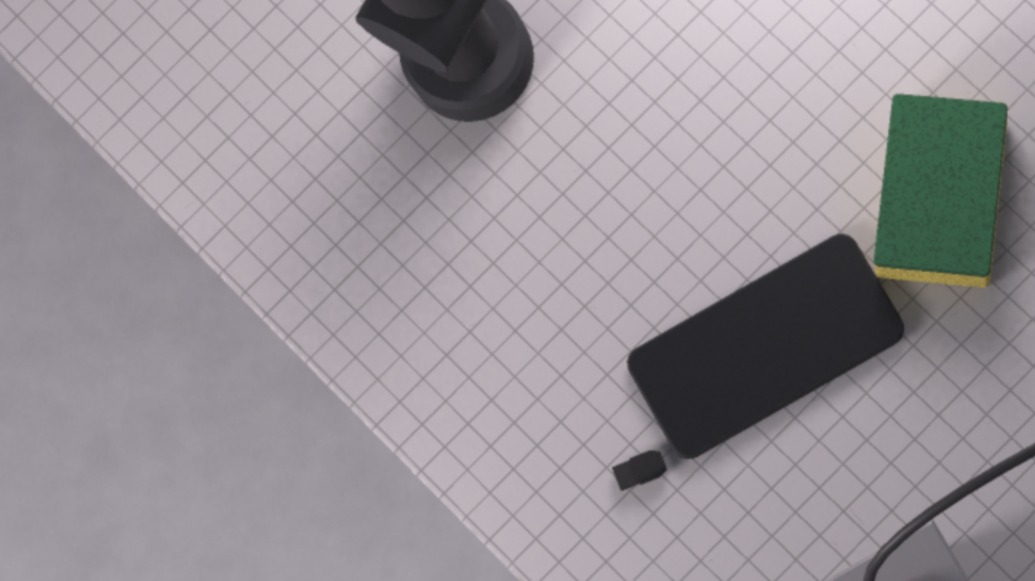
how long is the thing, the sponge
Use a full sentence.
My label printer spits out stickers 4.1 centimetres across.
The overall length of the sponge works out to 11 centimetres.
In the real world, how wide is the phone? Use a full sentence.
The physical width of the phone comes out to 8 centimetres.
